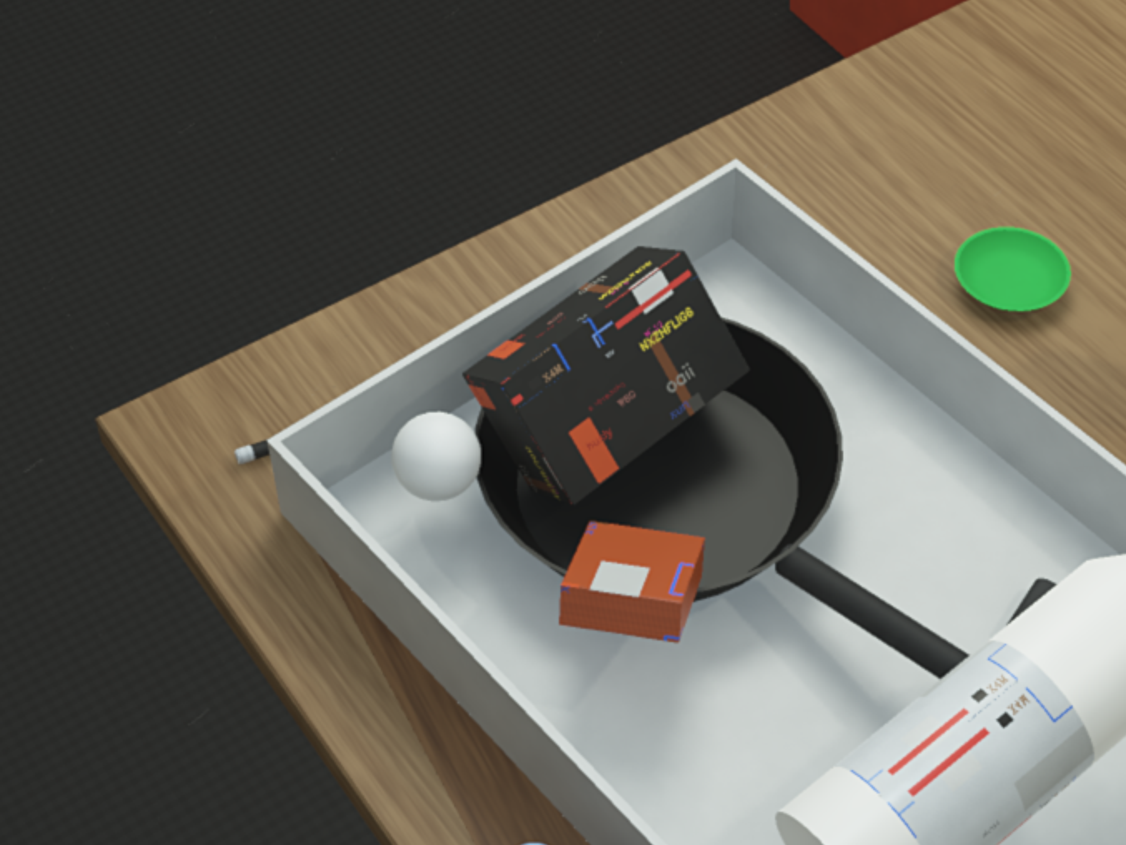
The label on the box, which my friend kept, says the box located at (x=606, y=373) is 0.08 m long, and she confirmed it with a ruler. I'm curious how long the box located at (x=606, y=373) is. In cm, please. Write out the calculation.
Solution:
Real size = 8.0 cm, as given
No estimate is needed, so the answer is 8.0 cm.
